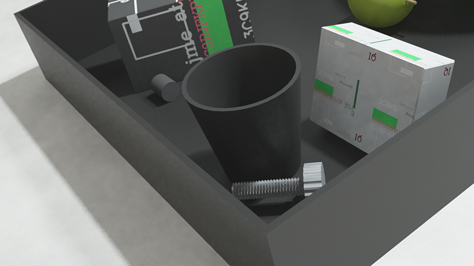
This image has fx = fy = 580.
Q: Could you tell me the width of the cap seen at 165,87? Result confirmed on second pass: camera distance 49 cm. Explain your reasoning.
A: Depth = 49.0 cm, as given
Edges: (159, 95), (171, 79)
Size in pixels = sqrt((171 - 159)^2 + (95 - 79)^2) = 20 px
Real size = depth * size in pixels / focal length = 49.0 * 20 / 580 = 1.7 cm
